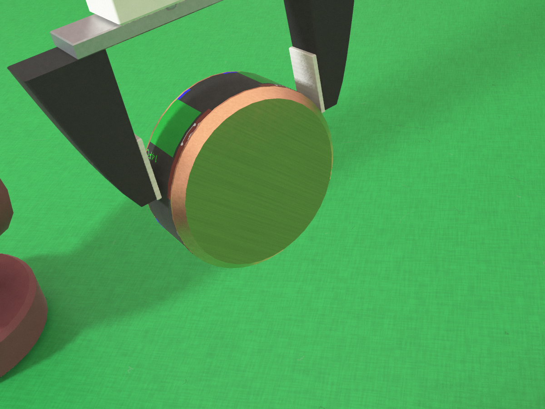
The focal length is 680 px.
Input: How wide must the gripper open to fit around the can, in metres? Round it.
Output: roughly 0.09 meters
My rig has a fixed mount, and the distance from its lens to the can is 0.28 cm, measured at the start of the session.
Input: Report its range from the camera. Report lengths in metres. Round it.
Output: About 0.28 meters, going by the photo. Is 0.28 cm a typo?
